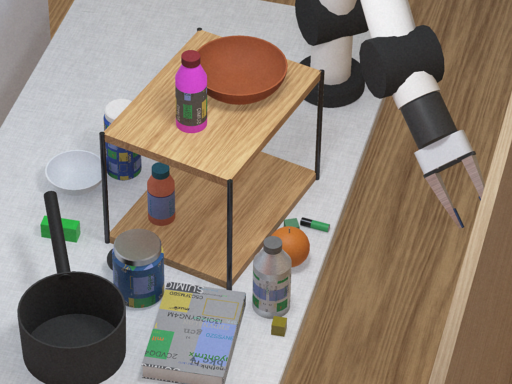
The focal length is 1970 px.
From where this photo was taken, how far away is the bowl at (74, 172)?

Maybe 3.46 metres.

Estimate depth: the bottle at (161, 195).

Depth: 3.3 metres.

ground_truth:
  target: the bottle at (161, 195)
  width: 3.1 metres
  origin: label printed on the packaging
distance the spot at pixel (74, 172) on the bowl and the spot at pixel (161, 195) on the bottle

roughly 0.23 metres

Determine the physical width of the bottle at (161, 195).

3.1 metres can't be right. It looks like about 0.05 metres.

